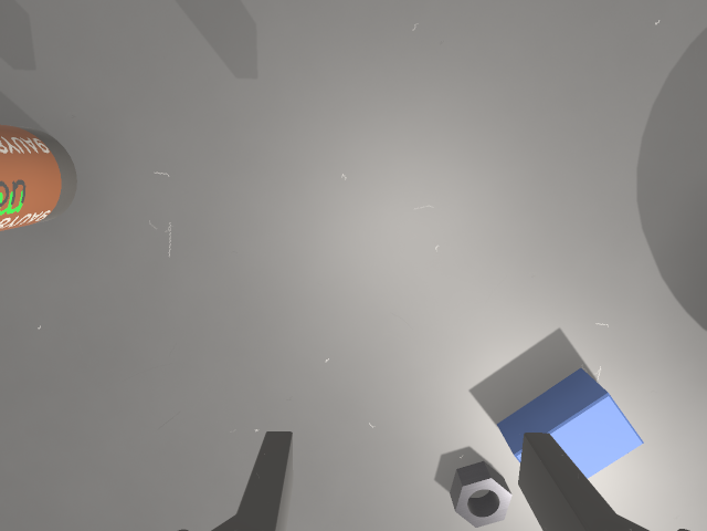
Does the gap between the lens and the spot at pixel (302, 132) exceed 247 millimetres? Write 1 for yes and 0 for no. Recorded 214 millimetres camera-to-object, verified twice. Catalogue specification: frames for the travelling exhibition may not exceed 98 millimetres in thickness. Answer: 0.
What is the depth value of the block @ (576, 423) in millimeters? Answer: 218 millimetres.
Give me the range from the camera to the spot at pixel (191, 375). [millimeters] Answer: Depth: 241 millimetres.
